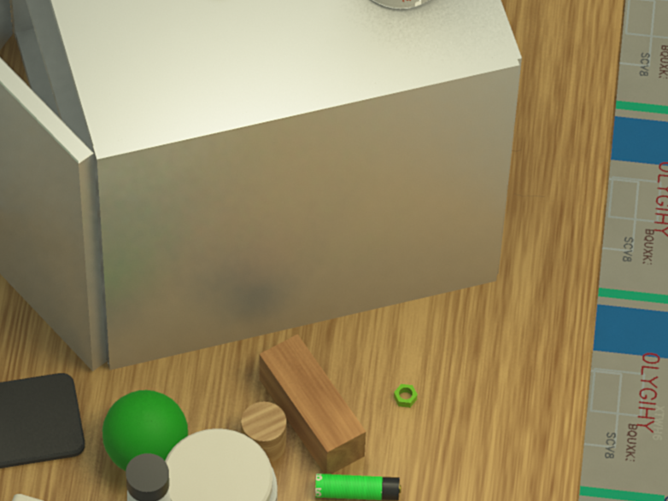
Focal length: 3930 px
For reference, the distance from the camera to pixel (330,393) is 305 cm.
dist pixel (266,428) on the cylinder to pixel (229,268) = 13 cm
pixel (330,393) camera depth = 305 cm
